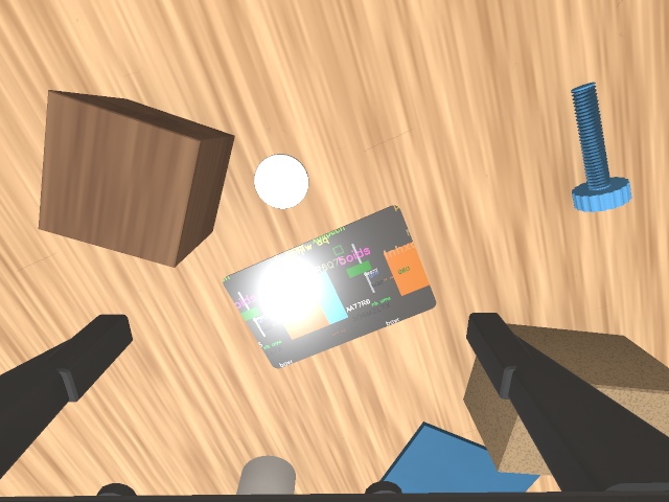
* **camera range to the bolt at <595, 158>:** 137 mm
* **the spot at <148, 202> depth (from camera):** 112 mm
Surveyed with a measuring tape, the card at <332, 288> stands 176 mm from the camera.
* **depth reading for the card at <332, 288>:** 176 mm
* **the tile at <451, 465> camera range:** 213 mm
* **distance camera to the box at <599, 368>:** 154 mm
